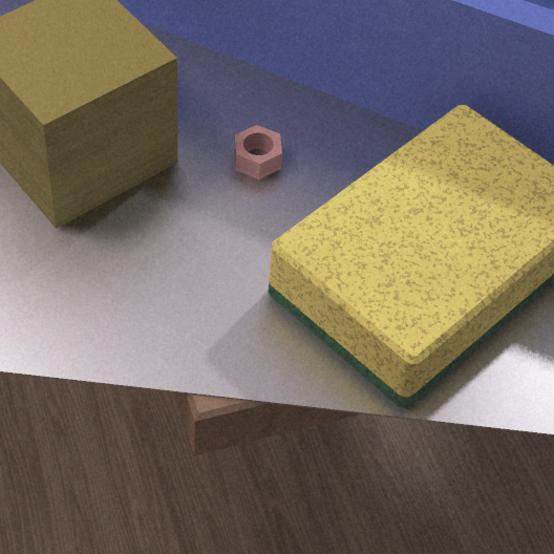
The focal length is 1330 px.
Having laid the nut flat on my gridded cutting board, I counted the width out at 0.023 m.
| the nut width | 0.023 m |
